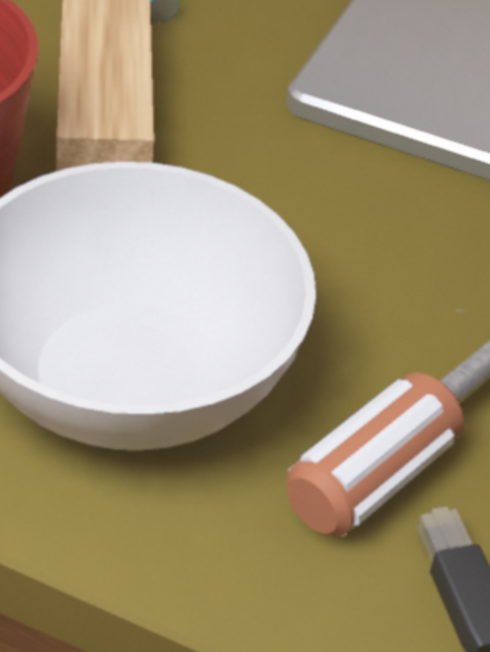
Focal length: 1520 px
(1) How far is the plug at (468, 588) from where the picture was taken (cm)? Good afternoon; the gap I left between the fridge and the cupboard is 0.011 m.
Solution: 44.7 centimeters
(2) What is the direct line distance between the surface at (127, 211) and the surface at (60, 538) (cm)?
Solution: 12.2 centimeters
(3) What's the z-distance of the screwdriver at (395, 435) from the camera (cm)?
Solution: 46.6 centimeters
